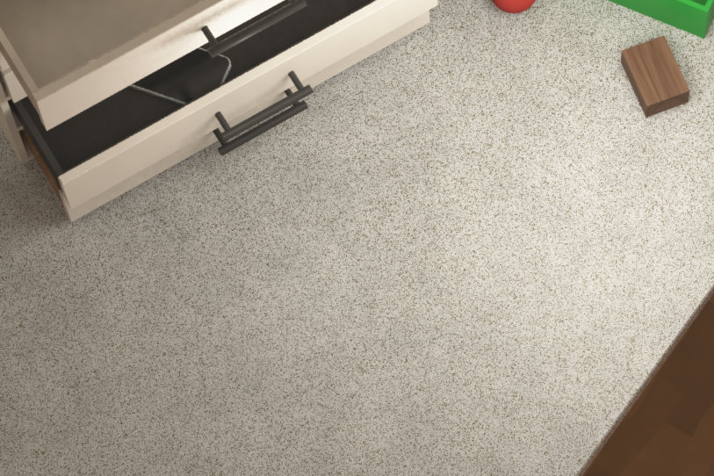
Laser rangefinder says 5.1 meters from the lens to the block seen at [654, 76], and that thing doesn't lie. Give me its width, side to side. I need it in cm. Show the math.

Distance from the camera ≈ 510.0 cm (as stated)
Edge pixels: (632, 86), (678, 65)
Span in the image = √((678 - 632)² + (86 - 65)²) = 51 px
Focal length ≈ 3130 px
True span = distance from the camera · span in the image / focal length = 510.0 · 51 / 3130 = 8.3 cm
